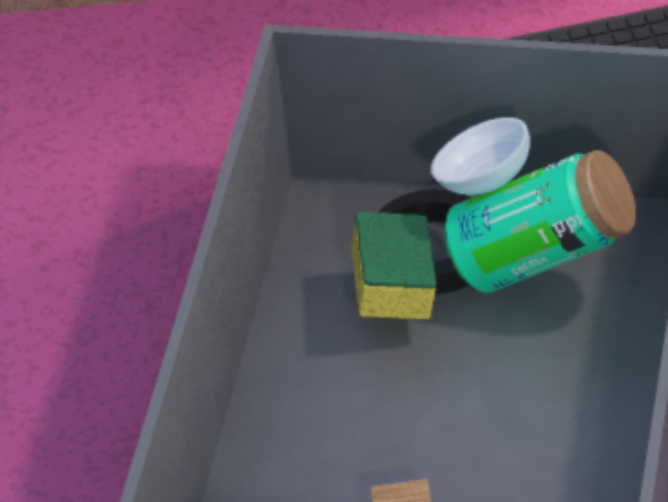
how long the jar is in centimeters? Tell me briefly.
Along its longest axis, the jar measures 16 cm.
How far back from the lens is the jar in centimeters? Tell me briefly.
Relative to the camera, the jar sits at a depth of 262 cm.
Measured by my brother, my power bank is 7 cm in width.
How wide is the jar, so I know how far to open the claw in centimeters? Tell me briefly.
The width of the jar is 8 cm.
